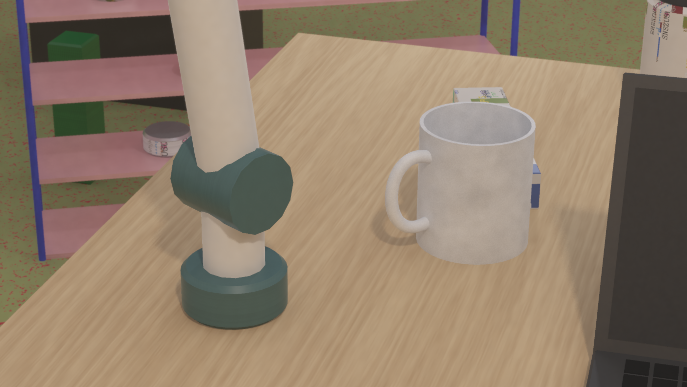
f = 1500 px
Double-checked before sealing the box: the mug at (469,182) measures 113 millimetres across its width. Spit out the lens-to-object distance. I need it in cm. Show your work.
Actual size ≈ 11.3 cm (as stated)
Edge pixels: (388, 177), (531, 186)
Size in pixels = sqrt((531 - 388)^2 + (186 - 177)^2) = 143 px
Depth = focal length * actual size / size in pixels = 1500 * 11.3 / 143 = 118.5 cm
